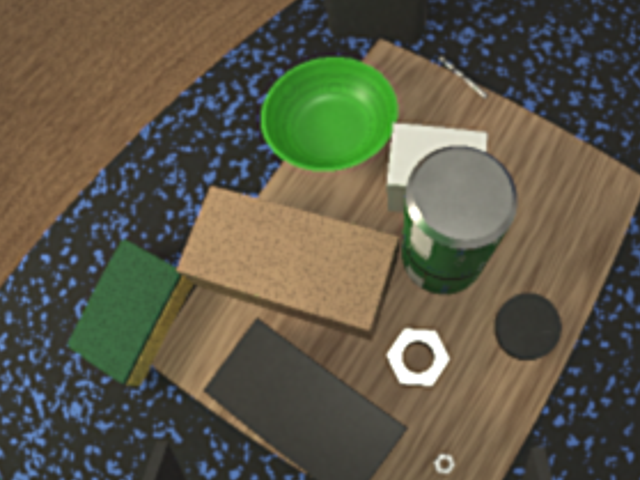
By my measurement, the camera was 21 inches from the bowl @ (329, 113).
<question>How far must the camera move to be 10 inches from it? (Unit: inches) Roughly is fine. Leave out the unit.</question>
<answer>11</answer>
